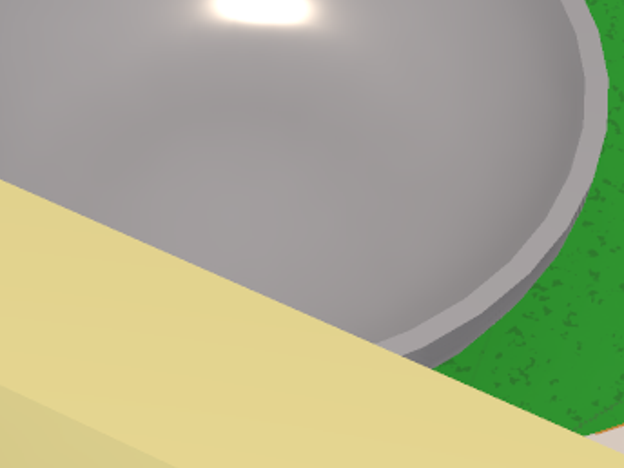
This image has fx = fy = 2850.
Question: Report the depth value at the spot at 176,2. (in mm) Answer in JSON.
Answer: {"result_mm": 404}

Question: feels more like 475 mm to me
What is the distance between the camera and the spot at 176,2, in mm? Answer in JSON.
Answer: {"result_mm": 404}

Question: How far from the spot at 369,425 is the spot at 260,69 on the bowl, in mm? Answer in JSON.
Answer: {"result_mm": 247}

